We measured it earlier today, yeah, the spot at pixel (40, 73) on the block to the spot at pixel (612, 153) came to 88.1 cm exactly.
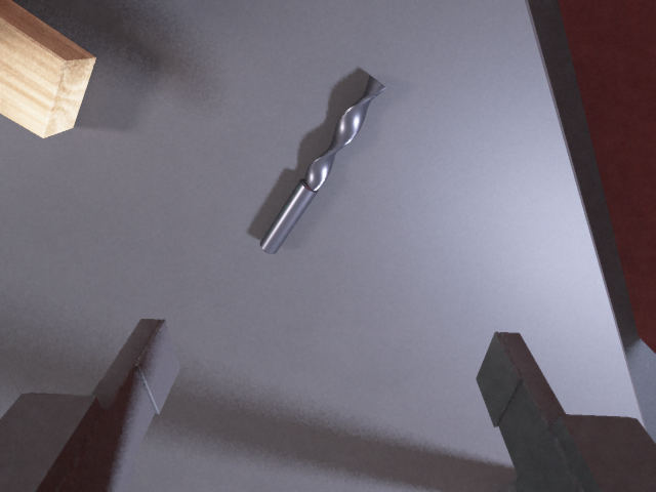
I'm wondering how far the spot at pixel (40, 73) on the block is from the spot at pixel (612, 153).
88.1 cm.
